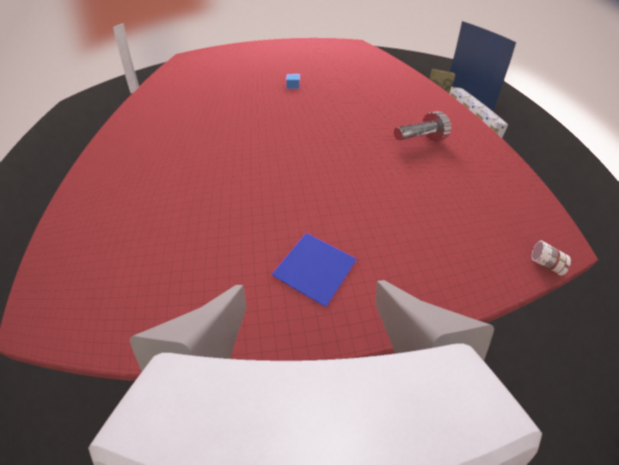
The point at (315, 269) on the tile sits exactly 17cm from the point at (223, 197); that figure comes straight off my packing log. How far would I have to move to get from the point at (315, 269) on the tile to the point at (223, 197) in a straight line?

17cm

